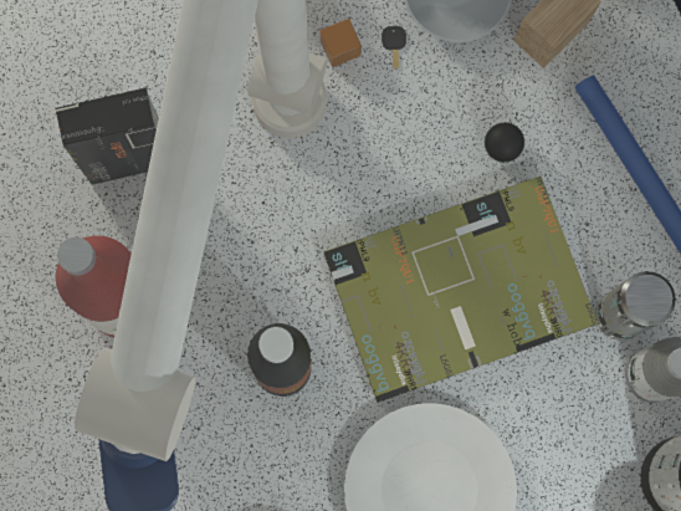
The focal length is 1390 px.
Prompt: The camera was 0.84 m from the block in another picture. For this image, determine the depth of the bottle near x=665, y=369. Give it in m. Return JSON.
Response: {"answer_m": 1.3}

